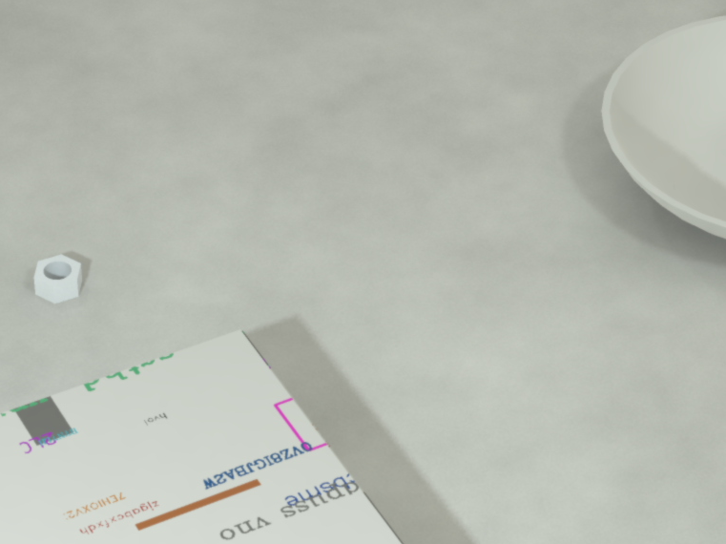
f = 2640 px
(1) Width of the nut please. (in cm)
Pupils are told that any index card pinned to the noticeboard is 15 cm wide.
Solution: 1.7 centimeters
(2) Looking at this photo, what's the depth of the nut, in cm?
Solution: 98 centimeters
